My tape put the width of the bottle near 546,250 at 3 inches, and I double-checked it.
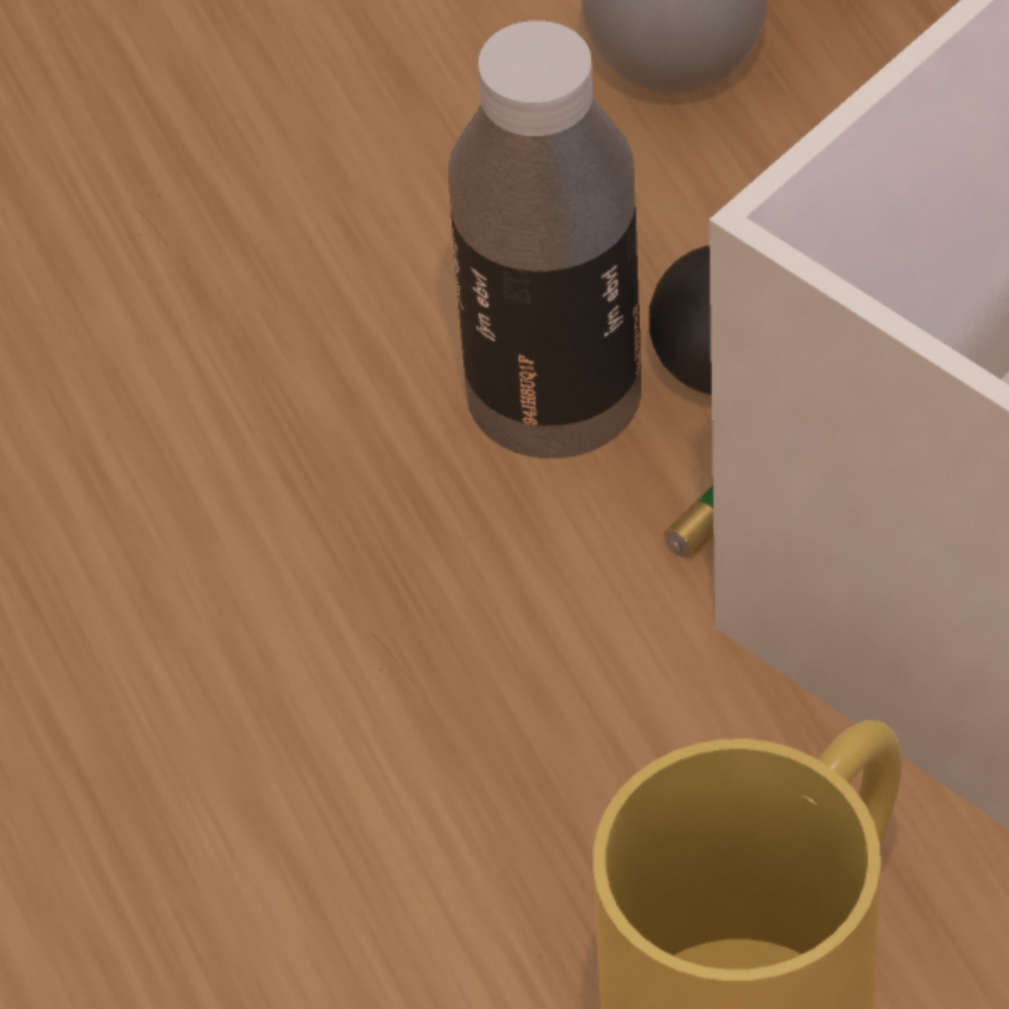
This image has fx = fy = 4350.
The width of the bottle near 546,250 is 3 inches.
